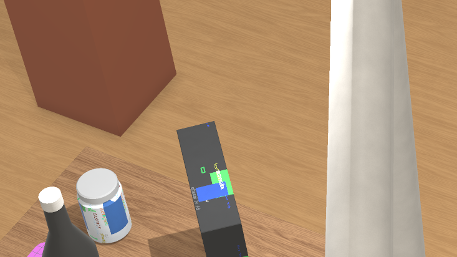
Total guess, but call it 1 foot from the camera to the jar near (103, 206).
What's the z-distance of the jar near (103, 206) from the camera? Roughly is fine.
About 8 feet
